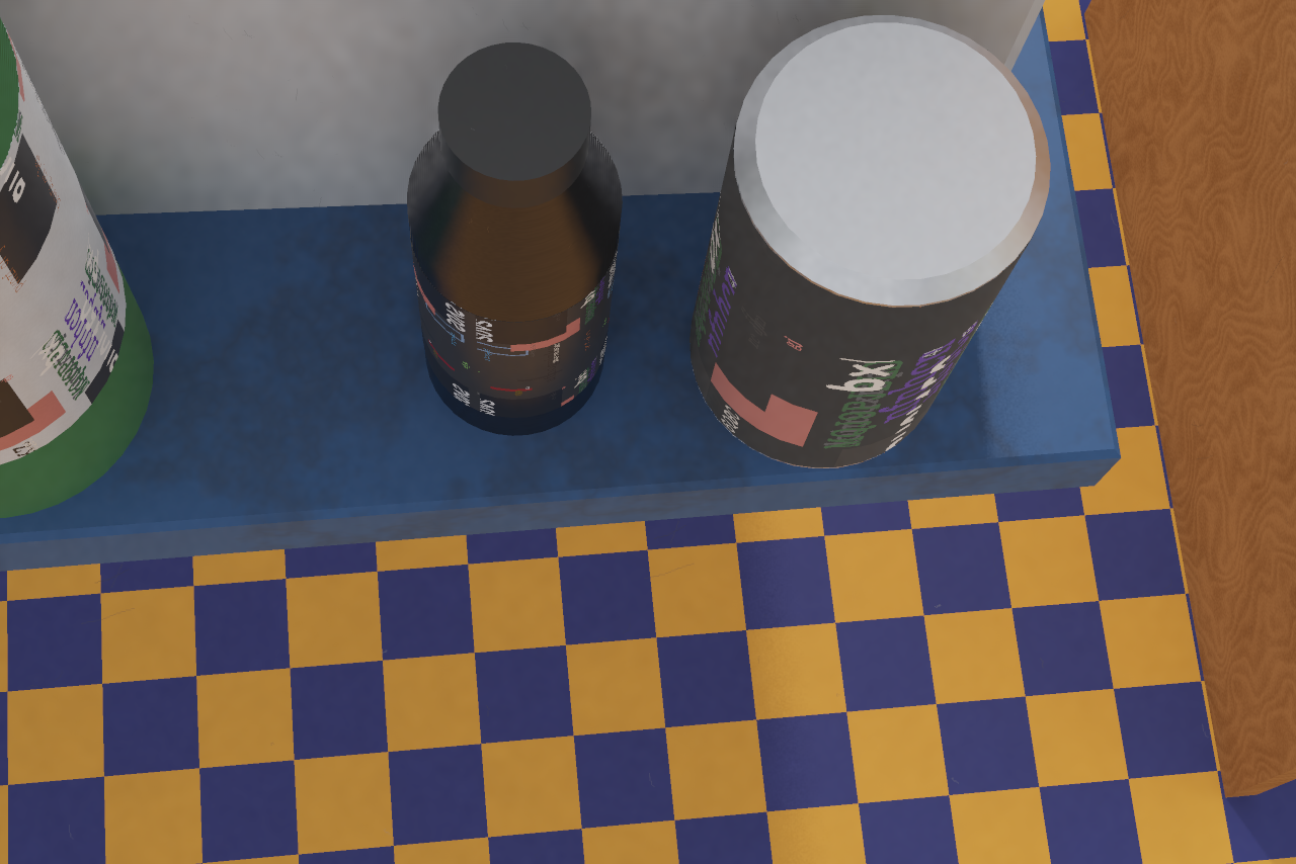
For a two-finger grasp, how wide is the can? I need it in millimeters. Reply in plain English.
Something like 63 mm.
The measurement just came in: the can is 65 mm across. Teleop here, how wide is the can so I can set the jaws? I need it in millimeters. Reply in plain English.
65 mm
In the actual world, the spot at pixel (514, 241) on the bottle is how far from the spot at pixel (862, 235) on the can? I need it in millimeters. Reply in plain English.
Straight line: 73 mm.
